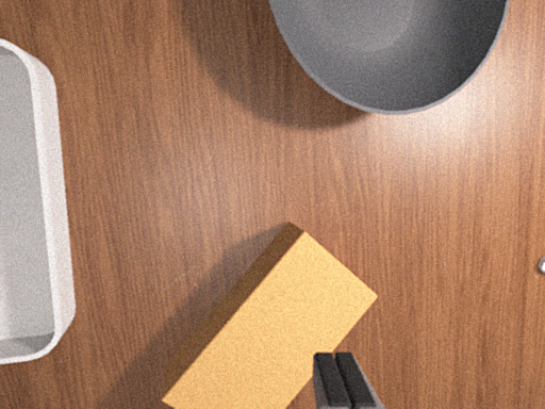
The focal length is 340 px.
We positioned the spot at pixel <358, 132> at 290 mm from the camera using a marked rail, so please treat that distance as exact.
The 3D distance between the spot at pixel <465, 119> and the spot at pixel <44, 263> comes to 373 mm.
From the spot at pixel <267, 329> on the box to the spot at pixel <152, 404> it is 125 mm.
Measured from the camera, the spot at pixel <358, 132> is 290 mm away.
